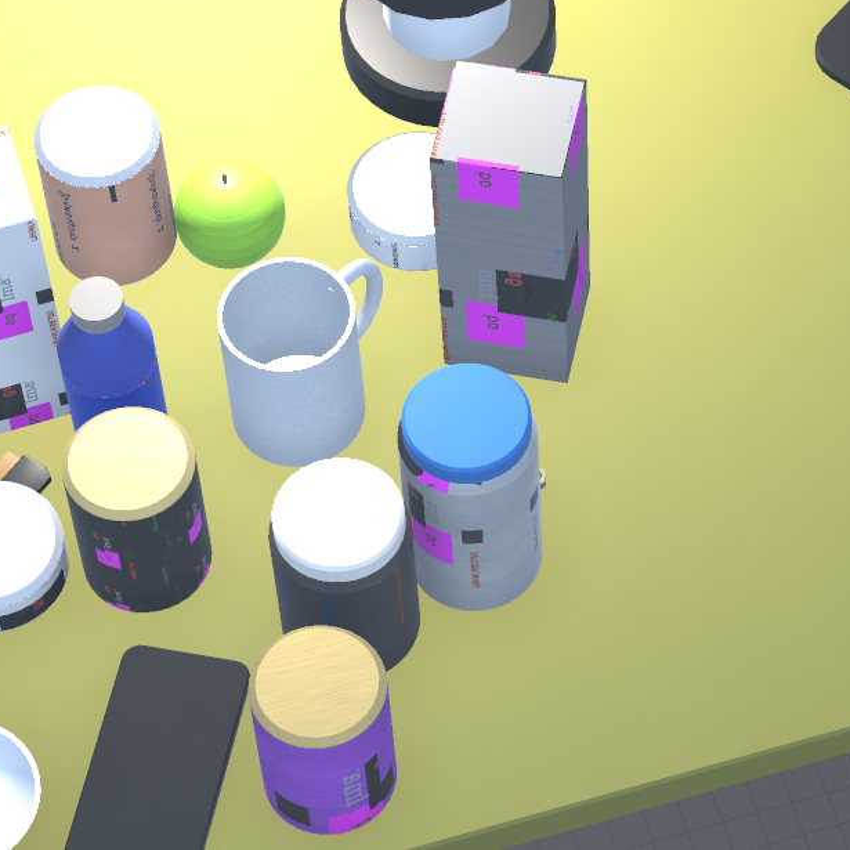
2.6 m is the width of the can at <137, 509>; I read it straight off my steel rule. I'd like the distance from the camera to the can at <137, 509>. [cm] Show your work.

2.6 m can't be right, so I'll go by the picture.
True span ≈ 7.3 cm
Edge pixels: (73, 524), (202, 495)
Apparent span = √((202 − 73)² + (524 − 495)²) = 132 px
Focal length ≈ 3890 px
Distance = focal length × true span ÷ apparent span = 3890 × 7.3 ÷ 132 = 215.1 cm
